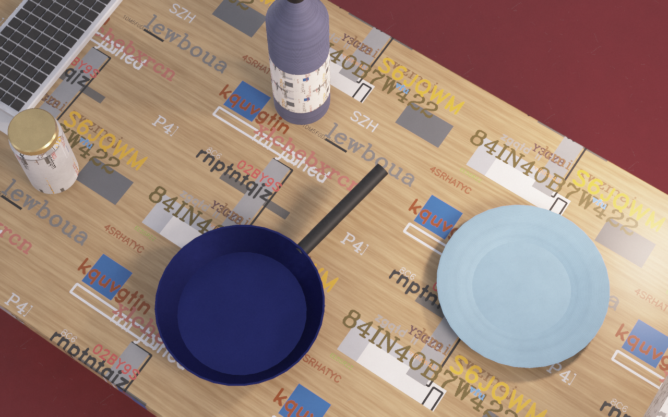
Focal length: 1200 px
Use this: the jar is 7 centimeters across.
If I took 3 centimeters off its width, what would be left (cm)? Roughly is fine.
4 centimeters
